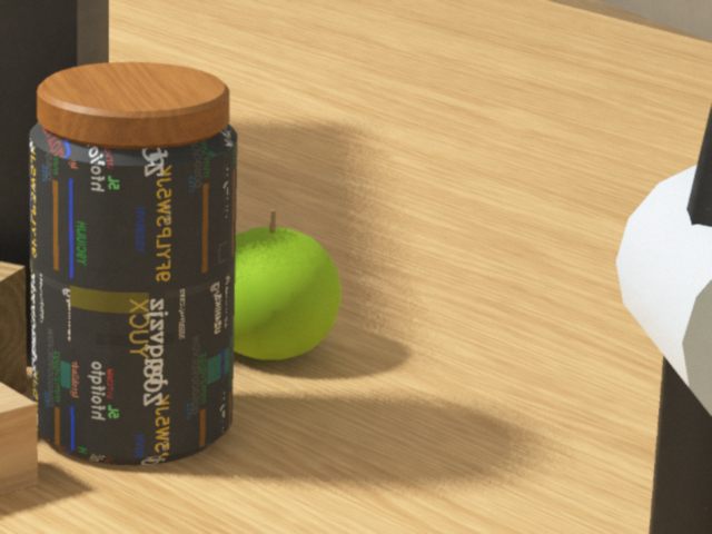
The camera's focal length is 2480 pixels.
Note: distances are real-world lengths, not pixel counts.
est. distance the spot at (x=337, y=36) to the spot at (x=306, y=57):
6 cm.
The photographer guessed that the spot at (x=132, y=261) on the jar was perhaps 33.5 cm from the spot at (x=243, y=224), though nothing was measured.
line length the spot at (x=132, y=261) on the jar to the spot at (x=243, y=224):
32.1 cm.
